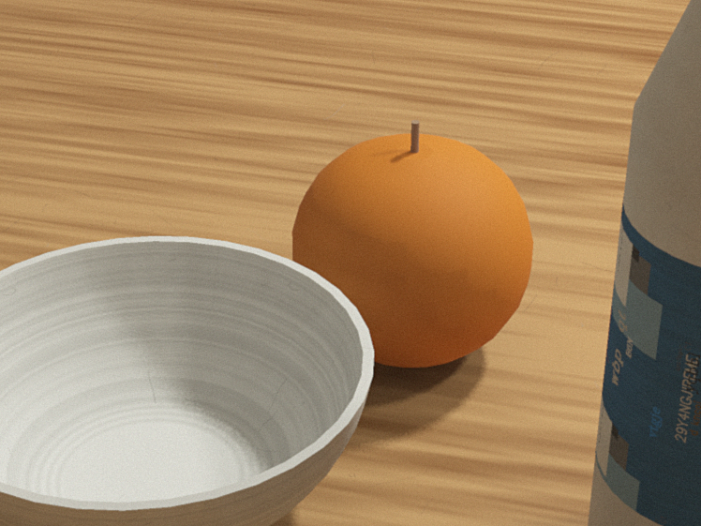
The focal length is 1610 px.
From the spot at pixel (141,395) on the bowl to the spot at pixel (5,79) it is 25.4 cm.
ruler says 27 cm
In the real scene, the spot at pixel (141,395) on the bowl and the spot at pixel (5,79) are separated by 27 cm, point to point.
